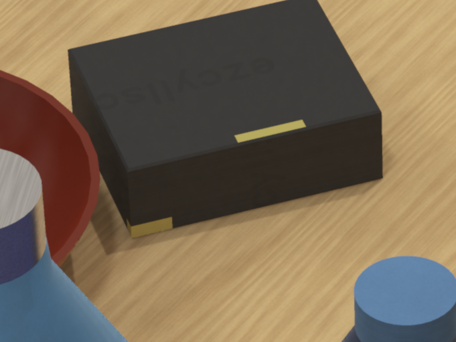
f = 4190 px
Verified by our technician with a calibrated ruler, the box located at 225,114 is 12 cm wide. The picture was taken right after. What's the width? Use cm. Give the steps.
True size = 12.0 cm, as given
No estimate is needed, so the answer is 12.0 cm.
